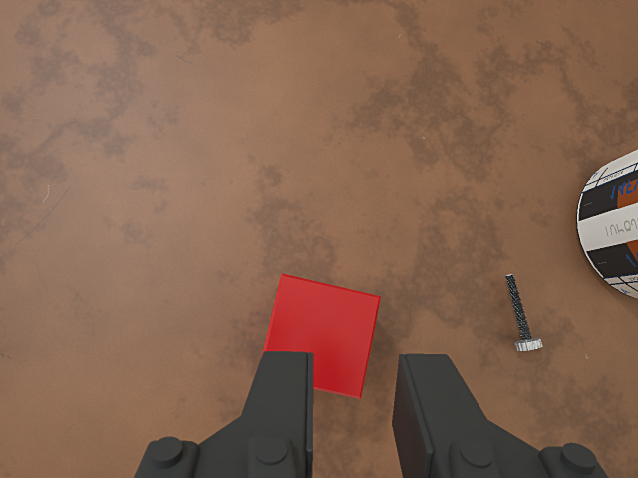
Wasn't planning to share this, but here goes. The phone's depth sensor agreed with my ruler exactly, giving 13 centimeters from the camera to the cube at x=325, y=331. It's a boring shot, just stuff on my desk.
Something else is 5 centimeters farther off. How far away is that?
18 centimeters
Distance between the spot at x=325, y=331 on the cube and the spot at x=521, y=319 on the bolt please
approximately 7.3 centimeters
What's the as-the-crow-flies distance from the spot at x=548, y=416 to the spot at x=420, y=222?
approximately 7.9 centimeters
